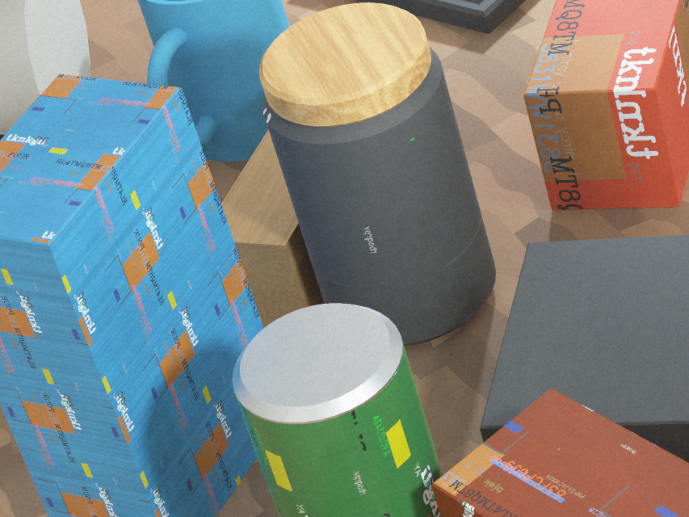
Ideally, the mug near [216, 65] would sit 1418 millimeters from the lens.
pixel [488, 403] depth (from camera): 1053 millimeters.
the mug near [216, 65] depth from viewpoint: 1283 millimeters.
